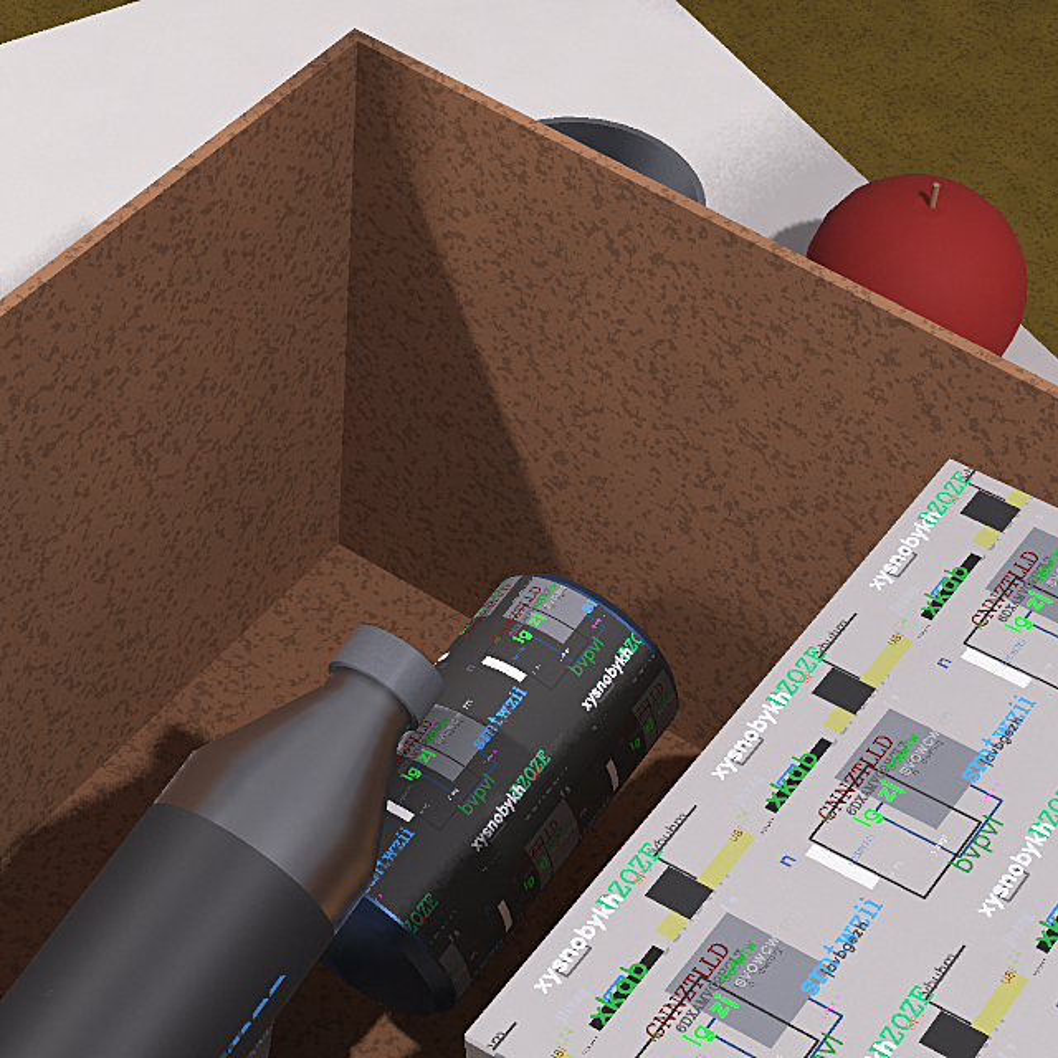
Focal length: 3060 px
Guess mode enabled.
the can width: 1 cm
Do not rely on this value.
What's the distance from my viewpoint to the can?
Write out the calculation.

Physical size: about 5.9 cm
Edge pixels: (403, 735), (565, 858)
Size in pixels = sqrt((565 - 403)^2 + (858 - 735)^2) = 203 px
Distance = focal length * physical size / size in pixels = 3060 * 5.9 / 203 = 88.9 cm
